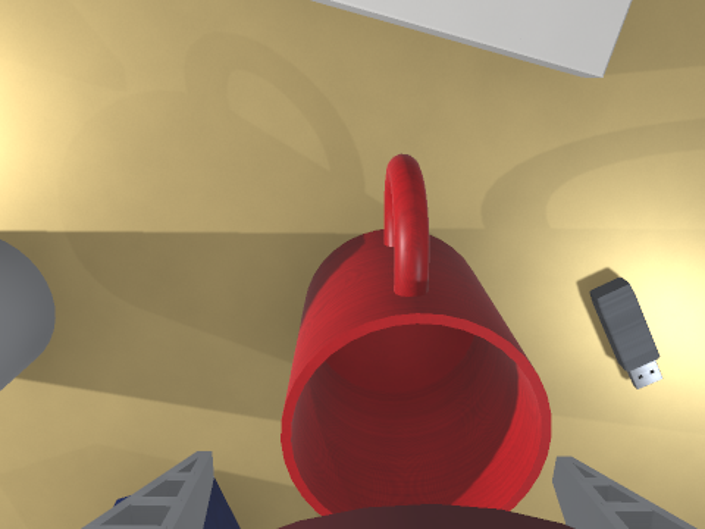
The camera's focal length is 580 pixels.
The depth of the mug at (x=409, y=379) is 25.9cm.
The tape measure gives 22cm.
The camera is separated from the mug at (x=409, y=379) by 22cm.
